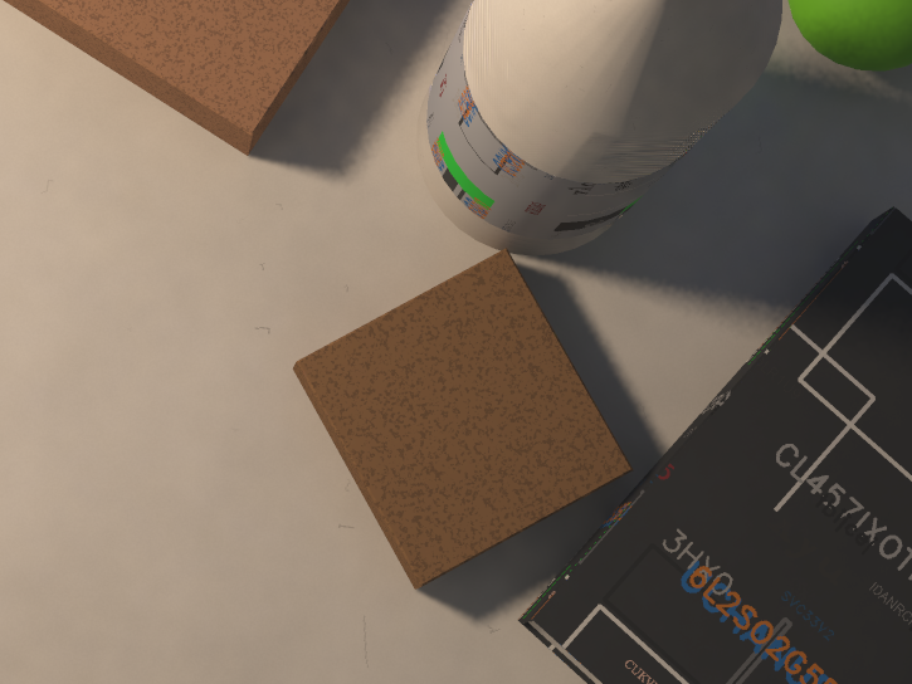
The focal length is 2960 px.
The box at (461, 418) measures 91 millimetres across.
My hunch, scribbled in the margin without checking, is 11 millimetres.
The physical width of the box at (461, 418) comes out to 91 millimetres.
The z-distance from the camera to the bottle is 867 millimetres.
